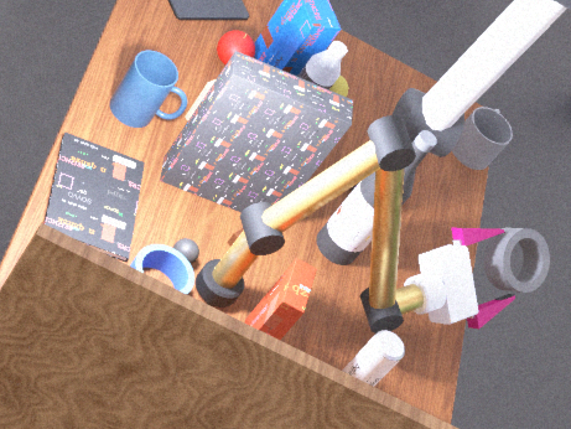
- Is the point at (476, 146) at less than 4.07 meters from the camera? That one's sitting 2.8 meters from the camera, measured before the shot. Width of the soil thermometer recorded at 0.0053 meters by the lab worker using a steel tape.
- yes
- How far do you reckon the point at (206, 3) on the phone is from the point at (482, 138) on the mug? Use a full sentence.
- A straight line from the point at (206, 3) on the phone to the point at (482, 138) on the mug would be 0.53 meters long.
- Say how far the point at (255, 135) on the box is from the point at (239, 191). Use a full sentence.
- Going straight from the point at (255, 135) on the box to the point at (239, 191) covers 0.13 meters.
